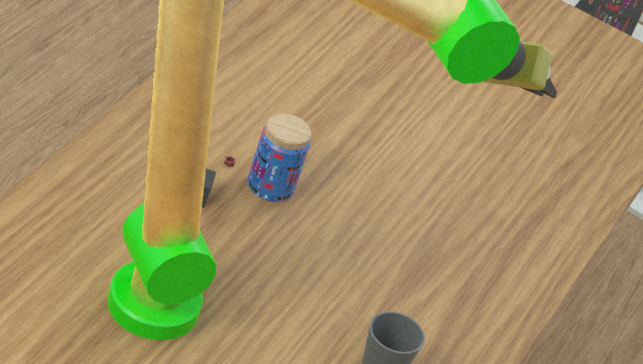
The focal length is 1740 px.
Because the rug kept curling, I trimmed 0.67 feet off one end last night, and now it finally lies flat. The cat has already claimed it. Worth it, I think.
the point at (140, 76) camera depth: 13 feet
